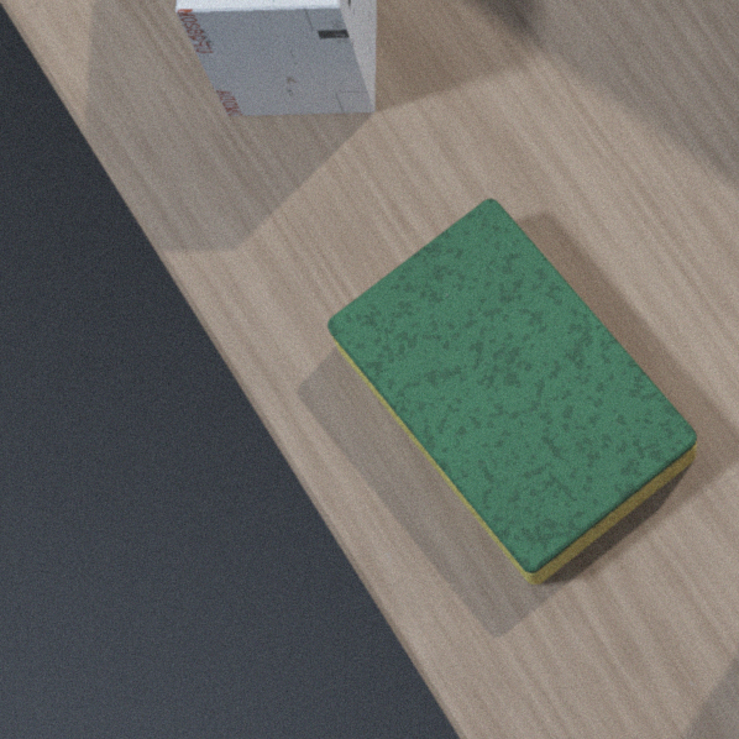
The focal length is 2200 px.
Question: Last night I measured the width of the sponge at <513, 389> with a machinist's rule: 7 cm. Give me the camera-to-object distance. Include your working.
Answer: True size: about 7.0 cm (your figure)
Endpoints: (428, 458), (598, 318)
Size in pixels = sqrt((598 - 428)^2 + (458 - 318)^2) = 220 px
Depth = focal length * true size / size in pixels = 2200 * 7.0 / 220 = 70.0 cm
